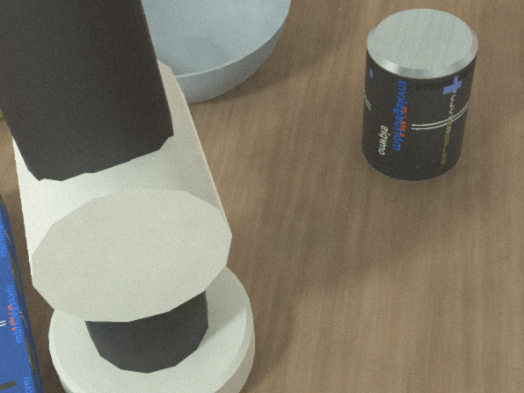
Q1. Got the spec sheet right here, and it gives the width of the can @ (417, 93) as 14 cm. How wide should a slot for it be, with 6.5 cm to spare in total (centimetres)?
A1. 20.5 cm.

